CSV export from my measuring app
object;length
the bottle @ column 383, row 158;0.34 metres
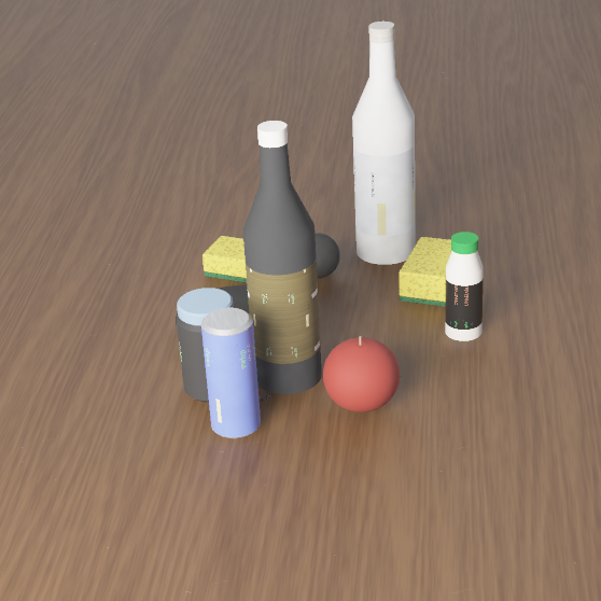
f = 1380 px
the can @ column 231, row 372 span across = 0.06 metres
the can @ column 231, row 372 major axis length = 0.16 metres
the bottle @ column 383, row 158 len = 0.34 metres
